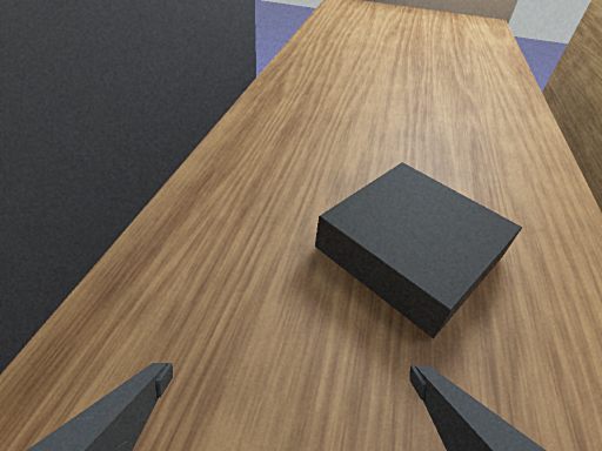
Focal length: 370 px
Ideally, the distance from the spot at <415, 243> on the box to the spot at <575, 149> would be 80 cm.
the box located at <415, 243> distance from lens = 36 cm
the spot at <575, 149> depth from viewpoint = 97.1 cm
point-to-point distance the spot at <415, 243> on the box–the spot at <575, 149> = 88.9 cm
